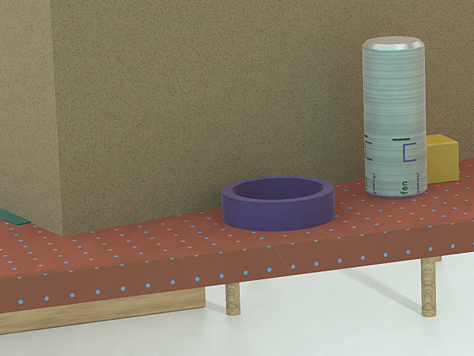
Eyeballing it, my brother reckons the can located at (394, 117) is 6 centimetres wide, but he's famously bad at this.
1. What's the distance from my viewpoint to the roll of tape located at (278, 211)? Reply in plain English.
The roll of tape located at (278, 211) sits 138 centimetres from the camera.
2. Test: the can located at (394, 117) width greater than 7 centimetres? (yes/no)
no
